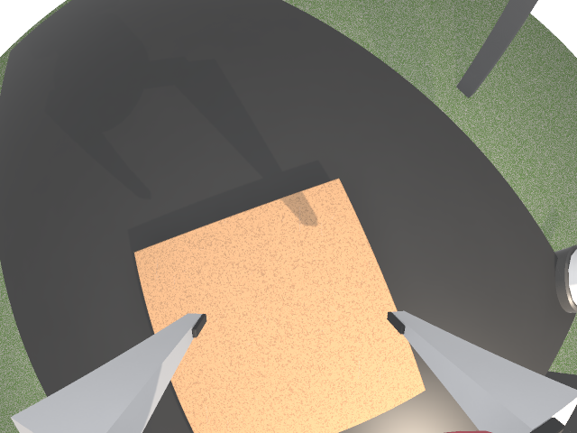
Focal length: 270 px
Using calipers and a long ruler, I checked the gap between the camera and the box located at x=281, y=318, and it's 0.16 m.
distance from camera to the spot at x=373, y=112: 0.23 m
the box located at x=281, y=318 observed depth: 0.16 m
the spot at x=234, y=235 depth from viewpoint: 0.18 m
